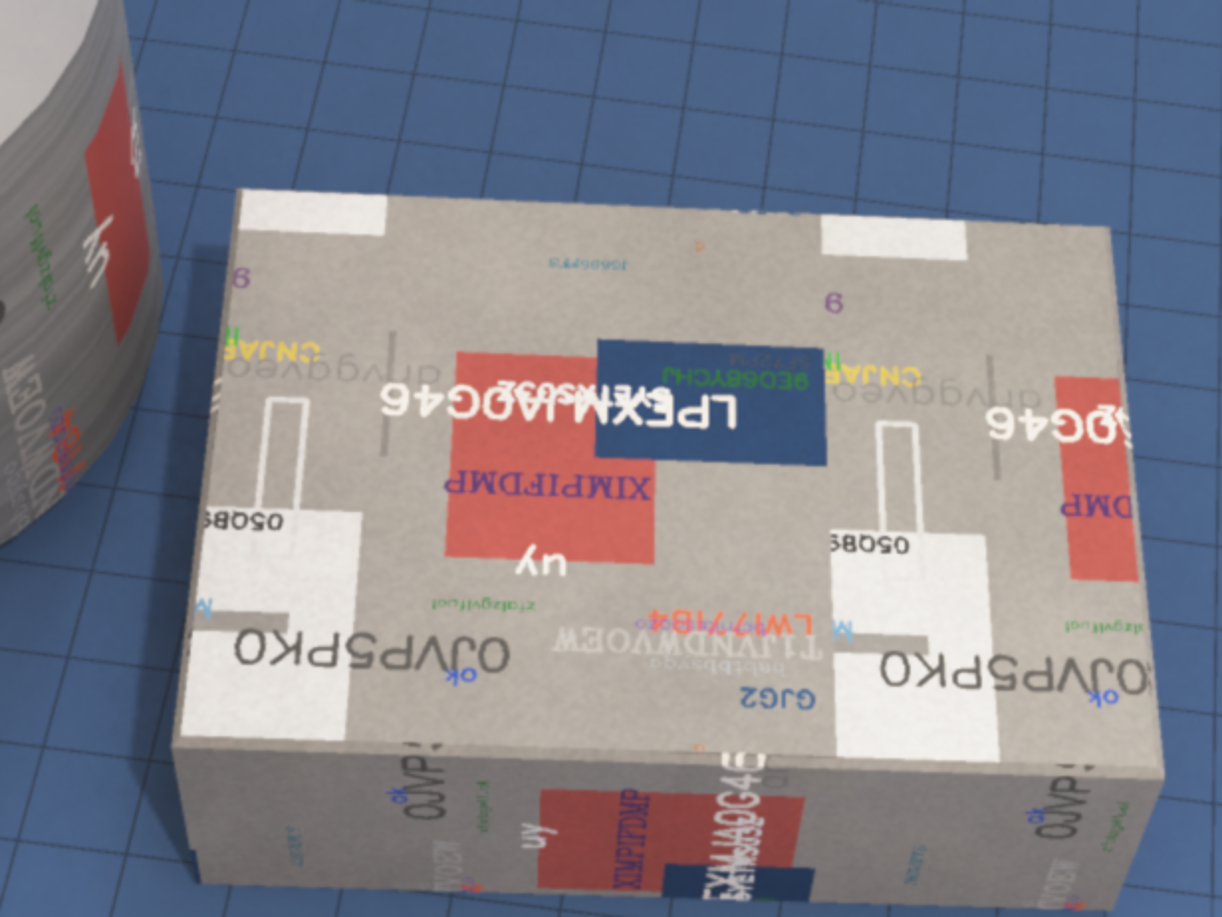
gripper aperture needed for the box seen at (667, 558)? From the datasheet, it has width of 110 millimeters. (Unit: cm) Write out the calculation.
Physical size = 11.0 cm (from the question)
Answer: 11.0 cm
